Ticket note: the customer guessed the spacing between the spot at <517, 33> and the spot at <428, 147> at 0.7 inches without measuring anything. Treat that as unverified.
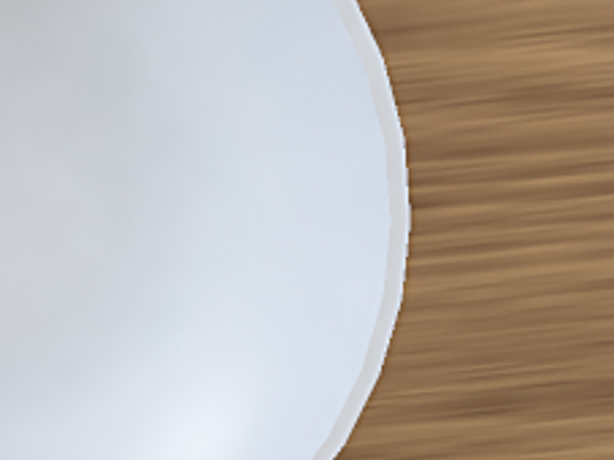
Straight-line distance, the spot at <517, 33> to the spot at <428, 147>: 1 inch.
